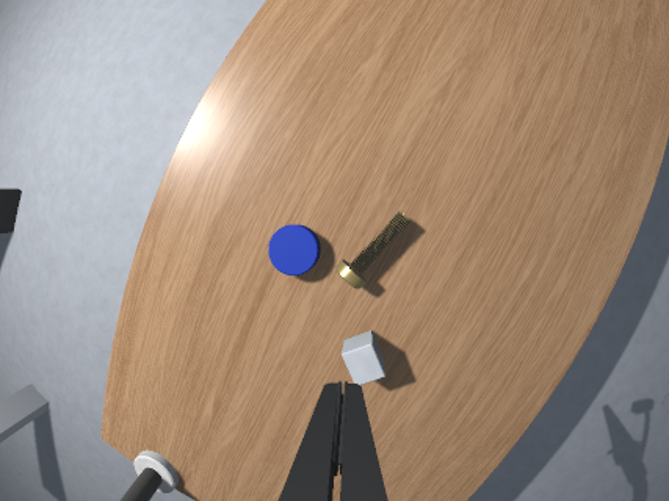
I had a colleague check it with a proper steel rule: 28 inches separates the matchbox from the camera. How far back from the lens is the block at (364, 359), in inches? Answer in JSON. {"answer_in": 14.4}
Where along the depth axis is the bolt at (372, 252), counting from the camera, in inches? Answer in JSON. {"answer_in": 14.9}
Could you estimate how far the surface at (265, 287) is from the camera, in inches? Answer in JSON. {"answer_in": 16.6}
